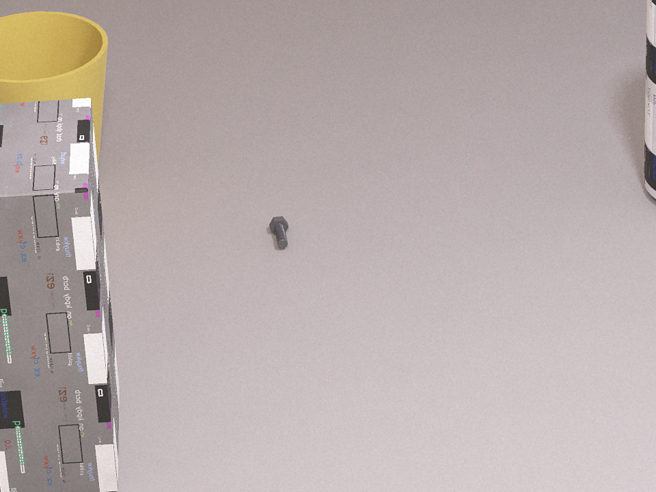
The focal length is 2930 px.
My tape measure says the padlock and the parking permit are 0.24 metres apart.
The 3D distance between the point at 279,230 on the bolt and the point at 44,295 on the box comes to 0.28 metres.
